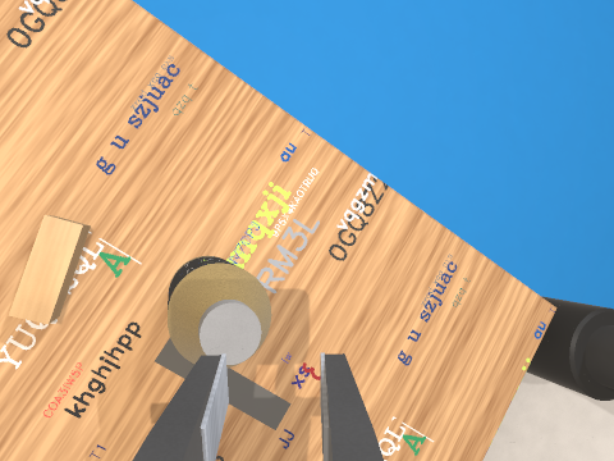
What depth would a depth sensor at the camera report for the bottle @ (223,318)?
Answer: approximately 242 millimeters
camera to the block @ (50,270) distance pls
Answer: approximately 341 millimeters
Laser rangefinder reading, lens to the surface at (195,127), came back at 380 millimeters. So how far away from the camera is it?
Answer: 380 millimeters
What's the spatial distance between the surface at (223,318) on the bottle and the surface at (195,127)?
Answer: approximately 200 millimeters
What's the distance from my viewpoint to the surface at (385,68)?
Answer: approximately 1326 millimeters
